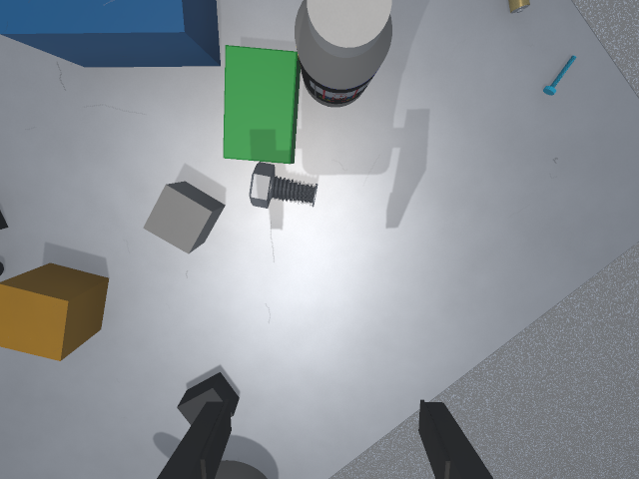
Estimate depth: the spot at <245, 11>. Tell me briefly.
Maybe 21.4 cm.
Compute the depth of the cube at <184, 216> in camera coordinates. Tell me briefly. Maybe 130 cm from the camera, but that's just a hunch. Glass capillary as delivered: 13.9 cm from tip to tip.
I'd say 21.2 cm.
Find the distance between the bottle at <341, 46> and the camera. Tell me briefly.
Roughly 12.6 cm from the viewpoint.
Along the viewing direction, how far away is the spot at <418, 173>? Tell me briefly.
Its depth is about 23.7 cm.
